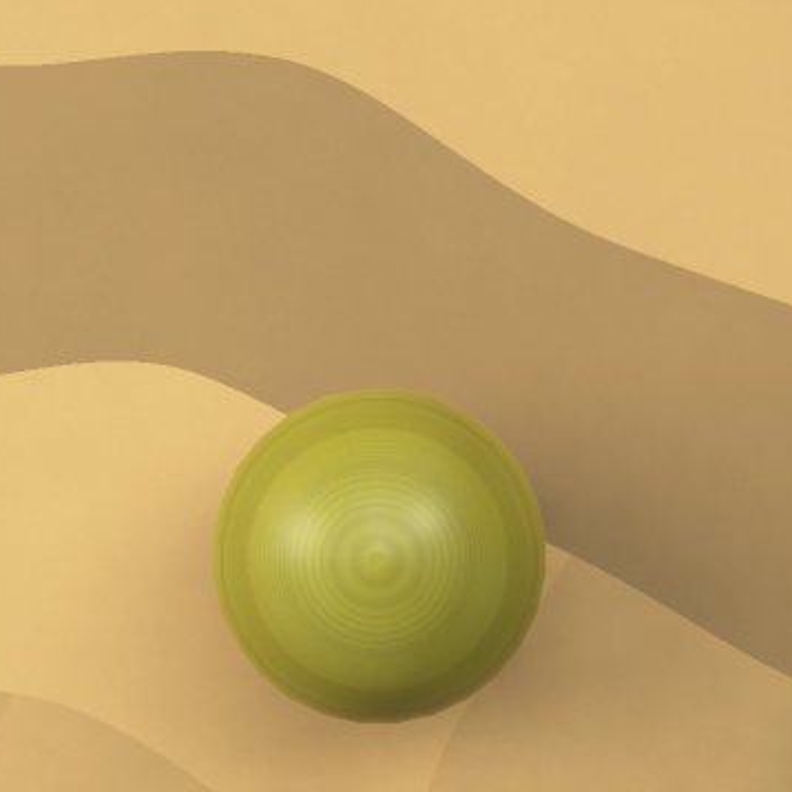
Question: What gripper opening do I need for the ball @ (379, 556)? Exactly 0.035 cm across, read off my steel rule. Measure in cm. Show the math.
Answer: 0.035 cm can't be right, so I'll go by the picture.
Depth ≈ 31.9 cm
Opposite edges: (213, 556), (545, 556)
Span in the image = 545 - 213 = 332 px
Focal length ≈ 3030 px
Real span = depth × span in the image / focal length = 31.9 × 332 / 3030 = 3.5 cm
